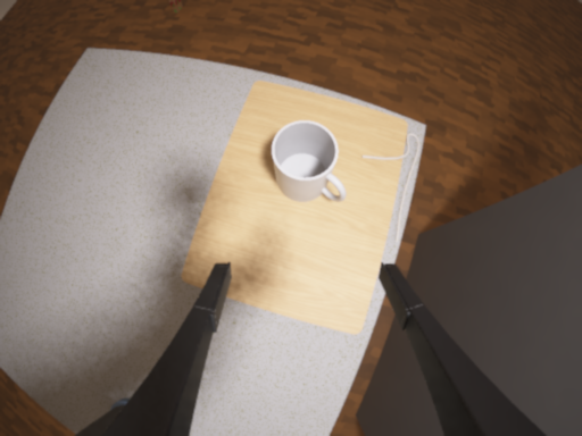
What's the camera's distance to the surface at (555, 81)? 1.512 metres
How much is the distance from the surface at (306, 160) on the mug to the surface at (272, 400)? 0.41 metres
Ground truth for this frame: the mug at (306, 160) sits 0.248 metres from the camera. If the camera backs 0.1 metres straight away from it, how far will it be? 0.348 metres
